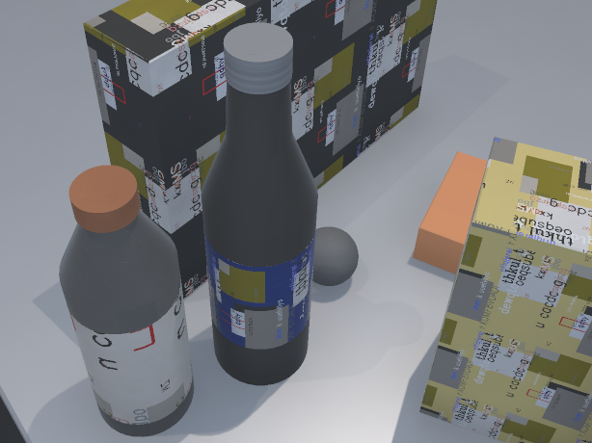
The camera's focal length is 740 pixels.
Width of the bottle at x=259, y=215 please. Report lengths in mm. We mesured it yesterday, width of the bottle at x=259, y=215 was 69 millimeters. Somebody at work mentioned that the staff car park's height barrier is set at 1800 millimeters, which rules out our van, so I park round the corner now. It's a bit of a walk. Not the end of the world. 69 millimeters
